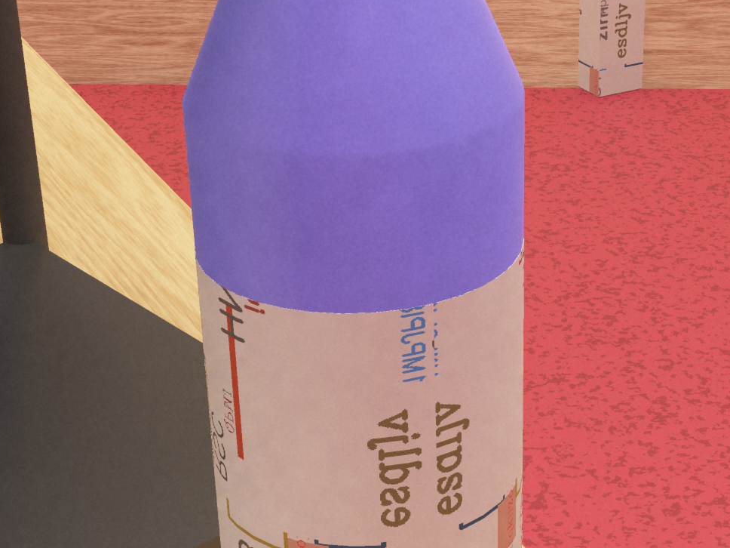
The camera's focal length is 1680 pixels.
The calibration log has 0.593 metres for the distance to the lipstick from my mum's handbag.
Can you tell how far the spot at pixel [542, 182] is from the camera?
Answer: 2.516 metres
